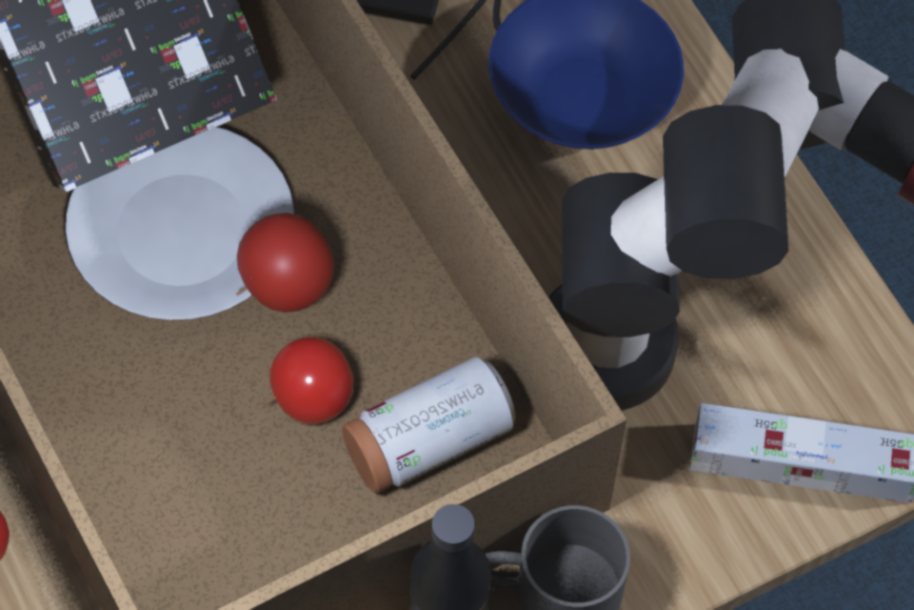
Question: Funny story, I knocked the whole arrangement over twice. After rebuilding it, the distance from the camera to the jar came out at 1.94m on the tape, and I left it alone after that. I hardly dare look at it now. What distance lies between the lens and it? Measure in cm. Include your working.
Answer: Depth ≈ 194.0 cm, as given
Answer: 194.0 cm
